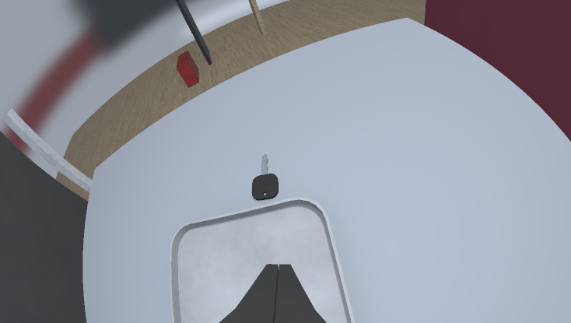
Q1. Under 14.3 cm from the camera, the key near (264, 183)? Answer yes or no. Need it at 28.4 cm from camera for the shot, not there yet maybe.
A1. No

